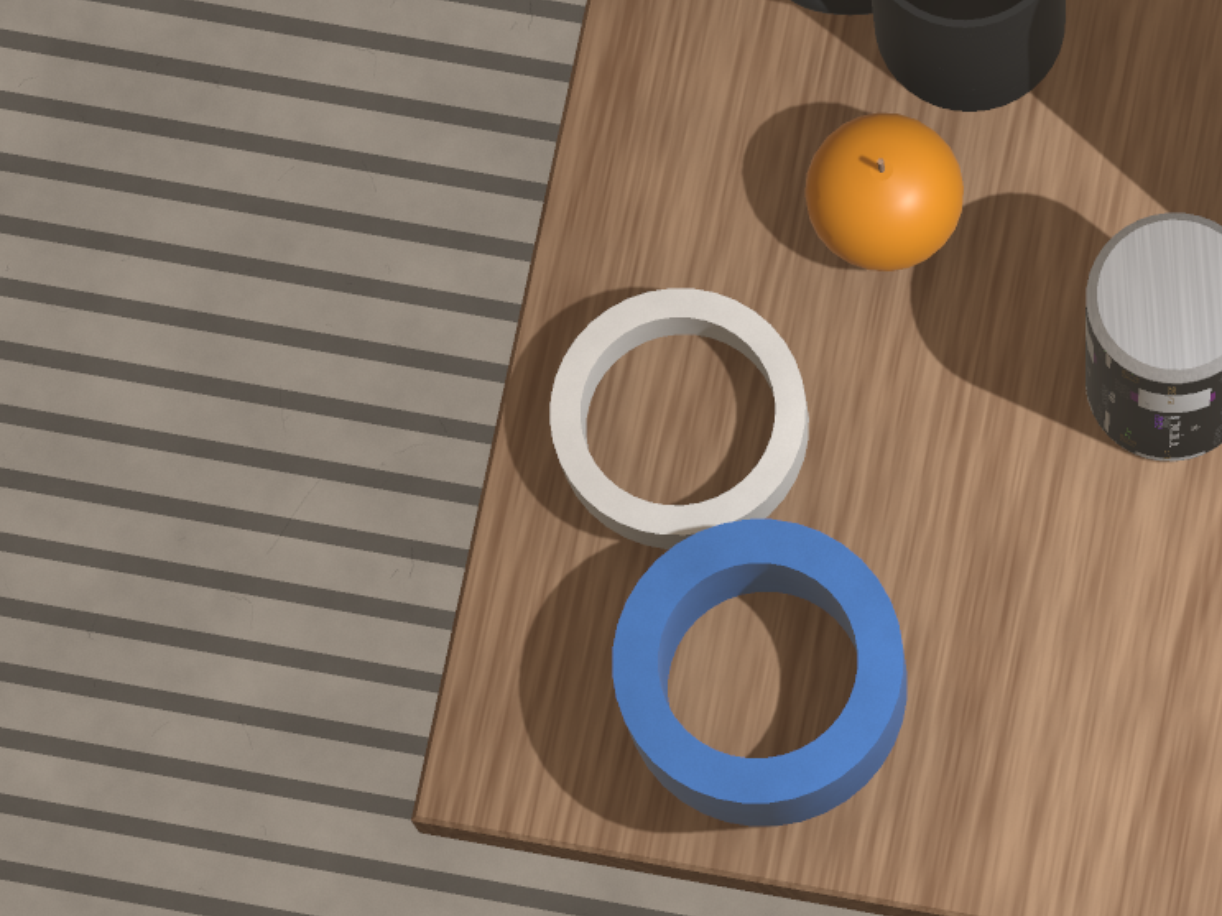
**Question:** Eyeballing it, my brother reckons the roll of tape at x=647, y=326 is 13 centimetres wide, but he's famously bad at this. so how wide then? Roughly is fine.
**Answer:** 10 centimetres

